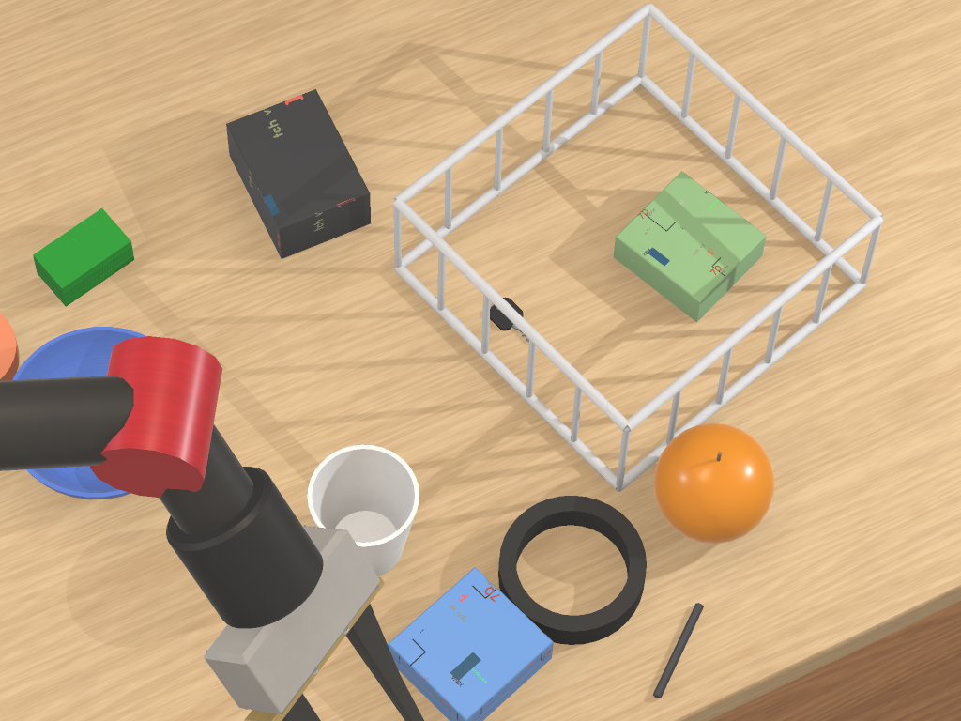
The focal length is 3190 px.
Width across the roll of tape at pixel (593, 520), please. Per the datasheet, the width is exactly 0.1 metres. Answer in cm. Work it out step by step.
True span = 10.0 cm (from the question)
Answer: 10.0 cm
